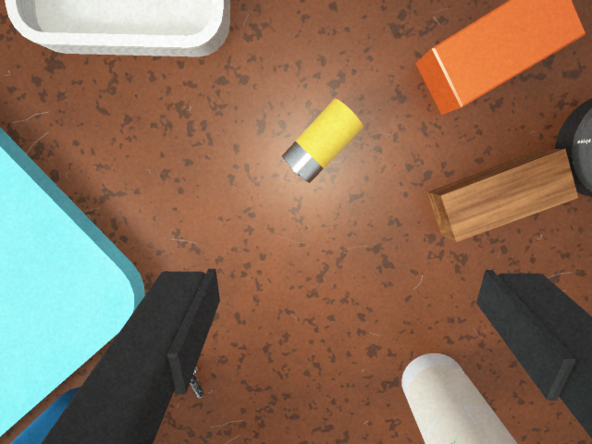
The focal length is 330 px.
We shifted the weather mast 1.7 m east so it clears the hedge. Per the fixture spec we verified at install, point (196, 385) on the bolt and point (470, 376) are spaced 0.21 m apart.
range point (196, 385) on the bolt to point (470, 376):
0.21 m
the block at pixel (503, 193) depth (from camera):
0.2 m
